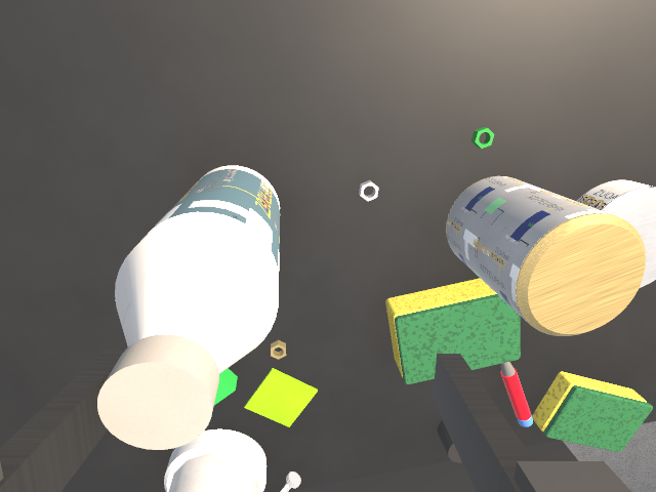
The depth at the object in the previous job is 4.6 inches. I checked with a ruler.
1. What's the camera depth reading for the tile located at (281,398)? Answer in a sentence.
The z-distance from the camera to the tile located at (281,398) is 14.1 inches.
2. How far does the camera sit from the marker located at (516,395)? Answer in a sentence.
In camera coordinates, the marker located at (516,395) has a depth of 14.6 inches.
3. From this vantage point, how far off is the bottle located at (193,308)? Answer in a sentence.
The camera sees the bottle located at (193,308) at a depth of 5.1 inches.
